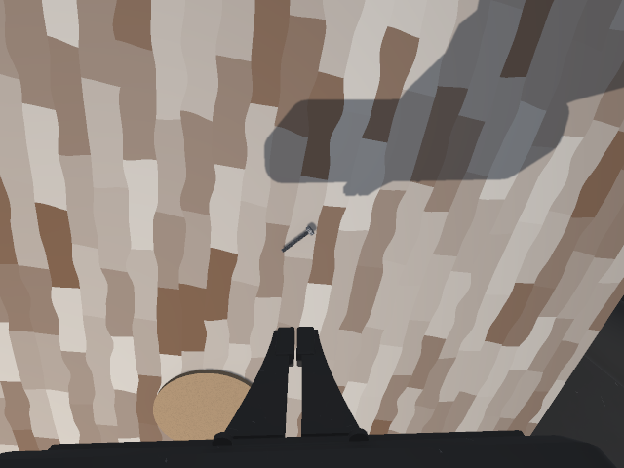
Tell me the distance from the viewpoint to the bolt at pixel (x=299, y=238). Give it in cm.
20.9 cm
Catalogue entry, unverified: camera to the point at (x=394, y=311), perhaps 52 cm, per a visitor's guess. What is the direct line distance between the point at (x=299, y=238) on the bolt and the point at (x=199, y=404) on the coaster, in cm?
19.2 cm
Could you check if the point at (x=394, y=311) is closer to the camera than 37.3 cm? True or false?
true
